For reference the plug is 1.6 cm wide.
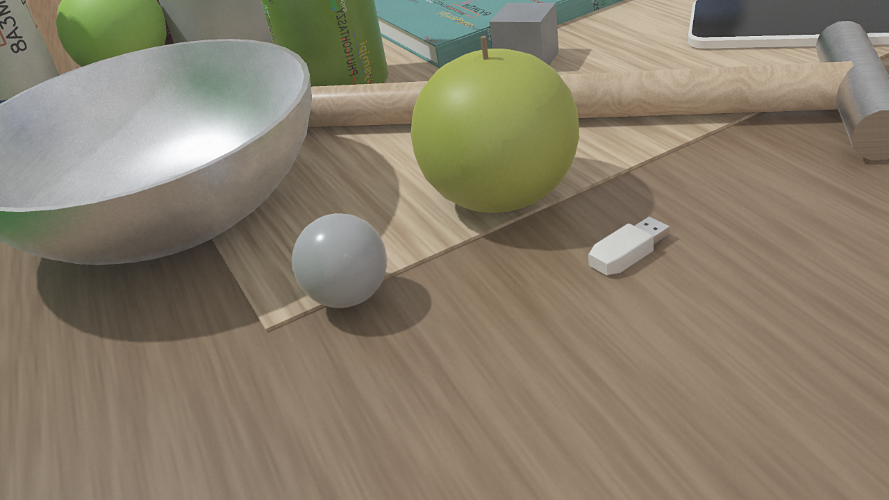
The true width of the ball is 3.8 cm.
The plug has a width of 1.6 cm.
